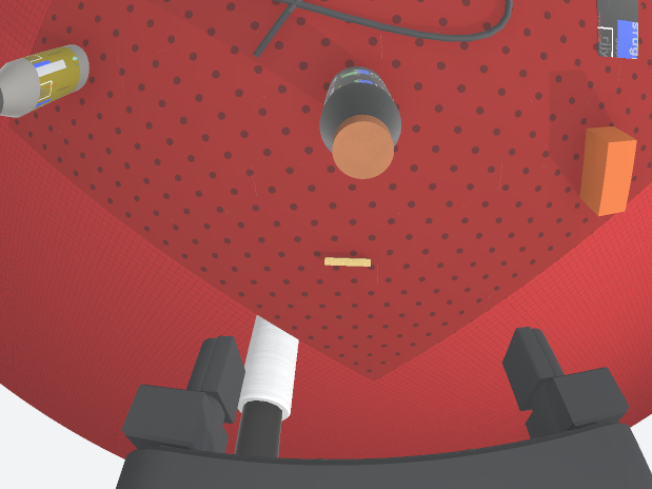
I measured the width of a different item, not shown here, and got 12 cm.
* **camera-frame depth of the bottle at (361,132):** 16.6 cm.
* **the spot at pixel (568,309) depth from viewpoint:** 156.3 cm.
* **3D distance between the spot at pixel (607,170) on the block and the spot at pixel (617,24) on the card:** 14.5 cm.
